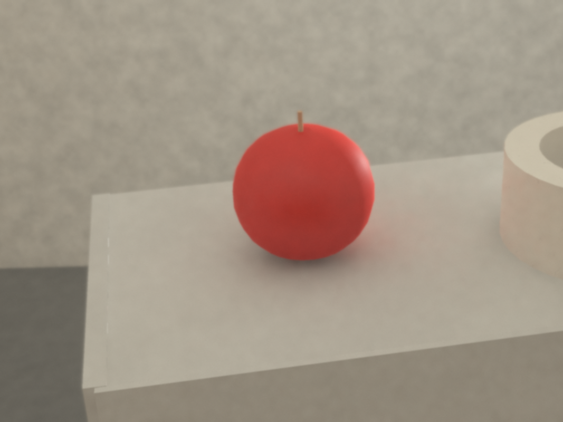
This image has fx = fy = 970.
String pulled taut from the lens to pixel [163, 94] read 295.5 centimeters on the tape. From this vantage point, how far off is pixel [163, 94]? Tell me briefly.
Depth: 295.5 centimeters.
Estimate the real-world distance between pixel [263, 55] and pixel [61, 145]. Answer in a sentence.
I get 69.8 centimeters.
